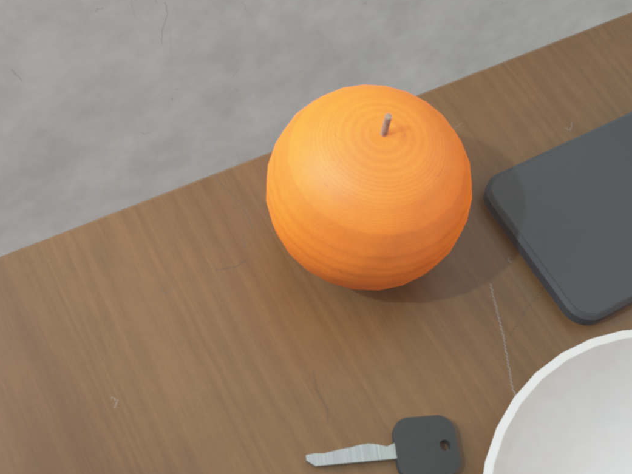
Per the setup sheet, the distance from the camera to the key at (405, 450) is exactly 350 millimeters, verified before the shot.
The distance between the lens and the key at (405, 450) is 350 millimeters.
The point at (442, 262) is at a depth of 393 millimeters.
